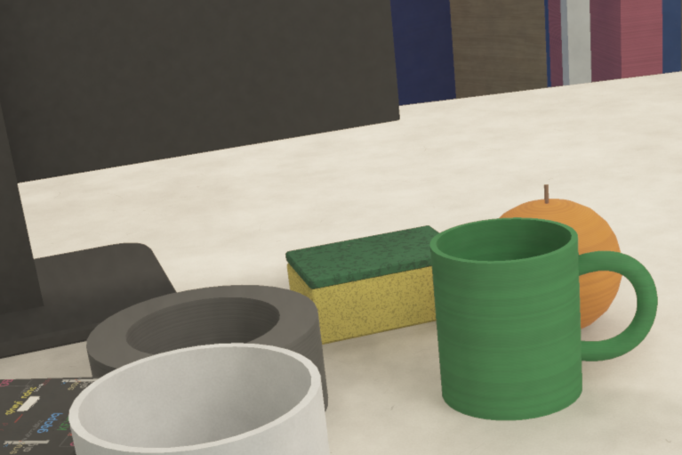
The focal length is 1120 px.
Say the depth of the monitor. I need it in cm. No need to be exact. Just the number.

71

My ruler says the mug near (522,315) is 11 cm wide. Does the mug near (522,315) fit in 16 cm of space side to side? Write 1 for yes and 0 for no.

1

